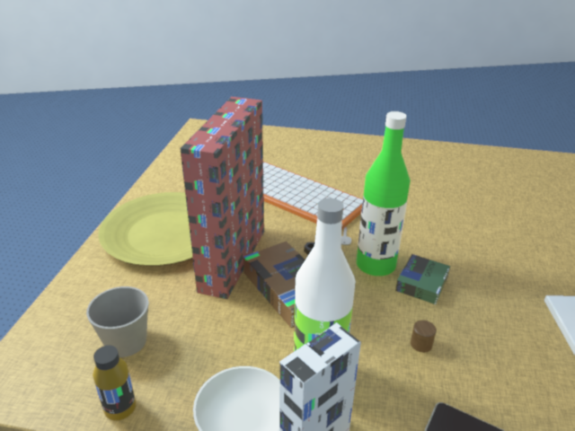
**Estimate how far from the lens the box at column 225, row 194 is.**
approximately 801 millimeters

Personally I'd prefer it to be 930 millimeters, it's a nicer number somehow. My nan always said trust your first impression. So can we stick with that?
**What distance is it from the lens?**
approximately 801 millimeters

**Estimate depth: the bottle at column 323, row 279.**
approximately 631 millimeters

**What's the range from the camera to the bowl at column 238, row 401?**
approximately 726 millimeters

